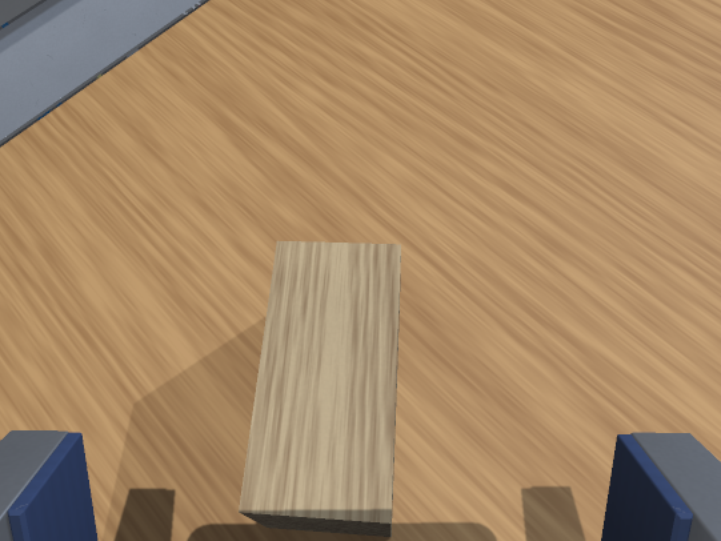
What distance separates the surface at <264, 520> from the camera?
approx. 134 mm
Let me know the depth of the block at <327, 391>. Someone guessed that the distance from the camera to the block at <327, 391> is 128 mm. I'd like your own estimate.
approx. 133 mm
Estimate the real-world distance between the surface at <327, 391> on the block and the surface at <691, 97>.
approx. 159 mm
